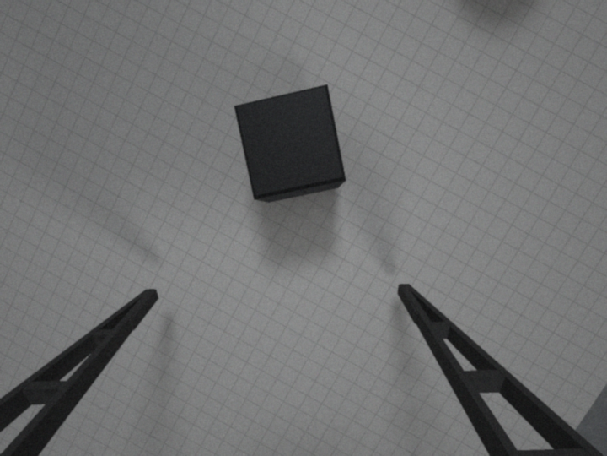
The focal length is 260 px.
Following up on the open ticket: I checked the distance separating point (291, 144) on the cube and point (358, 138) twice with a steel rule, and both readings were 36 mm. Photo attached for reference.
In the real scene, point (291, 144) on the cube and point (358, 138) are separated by 36 mm, point to point.
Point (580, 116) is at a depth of 93 mm.
